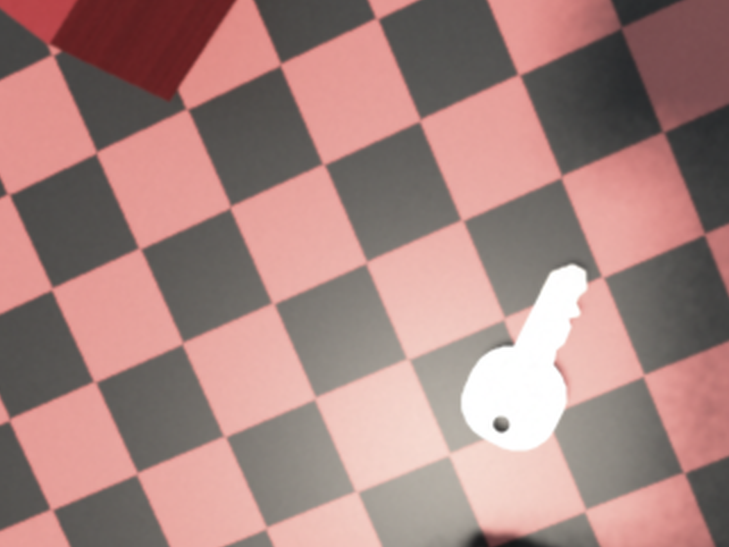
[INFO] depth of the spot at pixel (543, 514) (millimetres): 127
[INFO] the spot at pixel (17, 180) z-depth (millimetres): 157
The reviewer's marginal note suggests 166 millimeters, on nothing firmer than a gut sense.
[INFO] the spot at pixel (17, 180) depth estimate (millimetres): 157
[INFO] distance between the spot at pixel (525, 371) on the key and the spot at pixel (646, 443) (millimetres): 28
